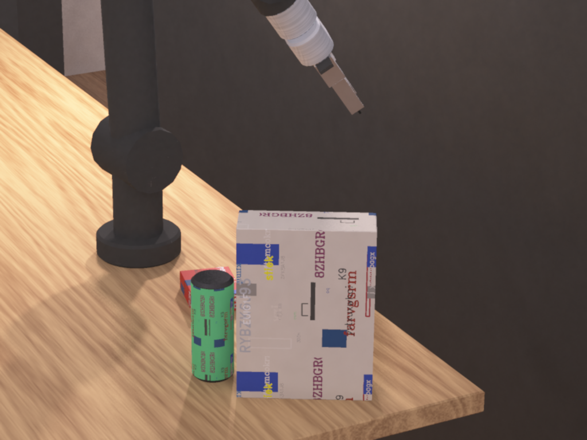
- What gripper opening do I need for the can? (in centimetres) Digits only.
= 5
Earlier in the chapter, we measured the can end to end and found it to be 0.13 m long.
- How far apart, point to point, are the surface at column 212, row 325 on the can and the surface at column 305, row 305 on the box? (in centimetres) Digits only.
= 12
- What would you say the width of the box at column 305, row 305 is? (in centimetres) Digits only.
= 15
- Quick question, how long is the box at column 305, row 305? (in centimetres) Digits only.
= 21
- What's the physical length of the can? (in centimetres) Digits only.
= 13
